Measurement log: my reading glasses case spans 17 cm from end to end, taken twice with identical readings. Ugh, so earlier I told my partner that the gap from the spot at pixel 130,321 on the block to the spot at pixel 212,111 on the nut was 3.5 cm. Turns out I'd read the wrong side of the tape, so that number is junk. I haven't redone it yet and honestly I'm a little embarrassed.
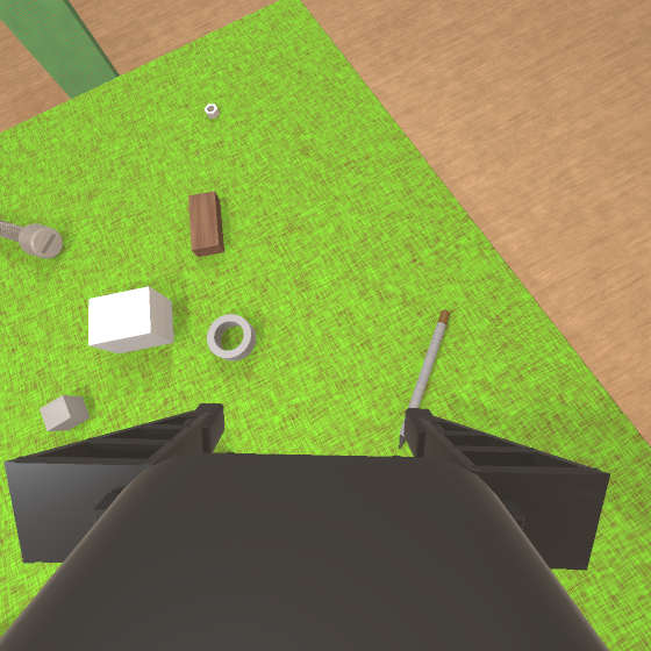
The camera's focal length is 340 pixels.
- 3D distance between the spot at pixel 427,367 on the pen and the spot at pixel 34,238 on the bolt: 46.2 cm
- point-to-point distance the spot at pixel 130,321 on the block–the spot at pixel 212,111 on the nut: 31.8 cm
